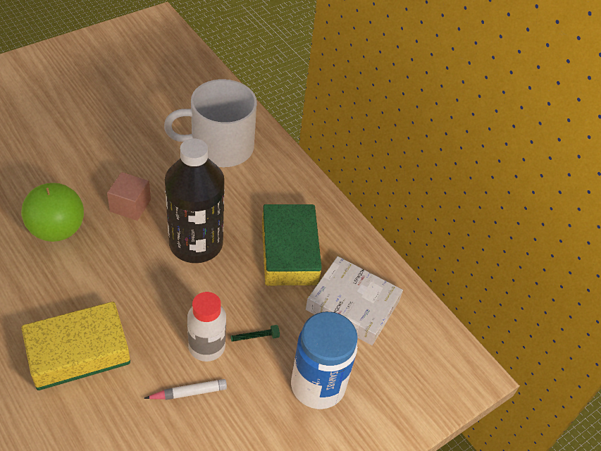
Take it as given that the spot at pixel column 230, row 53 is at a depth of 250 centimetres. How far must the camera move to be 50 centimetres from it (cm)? 200 centimetres.
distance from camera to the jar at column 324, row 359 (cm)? 78 centimetres.
